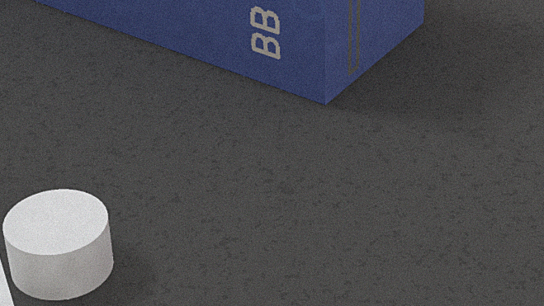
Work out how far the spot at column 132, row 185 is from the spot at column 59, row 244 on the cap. The distance is about 36 millimeters.
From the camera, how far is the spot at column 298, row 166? Roughly 275 millimeters.
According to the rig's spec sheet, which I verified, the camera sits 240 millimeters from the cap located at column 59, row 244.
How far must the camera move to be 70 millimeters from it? Going by the figure you gave, it's 170 millimeters.
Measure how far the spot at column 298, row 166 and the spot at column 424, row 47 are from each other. 58 millimeters
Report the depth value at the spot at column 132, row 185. Depth: 274 millimeters.
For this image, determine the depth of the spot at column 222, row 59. 309 millimeters from the camera.
